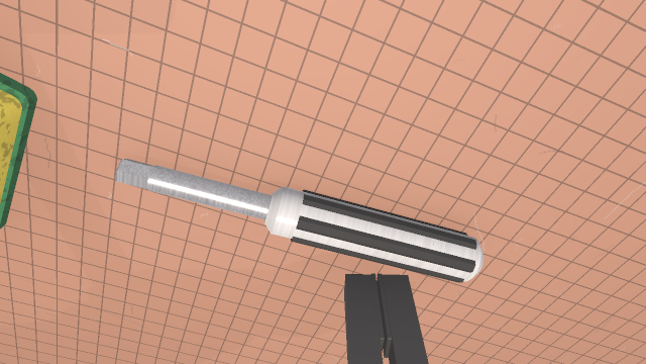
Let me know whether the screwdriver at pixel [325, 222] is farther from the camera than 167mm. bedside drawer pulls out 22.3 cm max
No.
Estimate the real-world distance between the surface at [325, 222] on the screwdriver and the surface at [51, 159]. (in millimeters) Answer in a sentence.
The straight-line distance between the surface at [325, 222] on the screwdriver and the surface at [51, 159] is 96mm.
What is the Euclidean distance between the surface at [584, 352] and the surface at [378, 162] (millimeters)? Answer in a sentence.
Taking depth into account, the surface at [584, 352] and the surface at [378, 162] are 150mm apart.
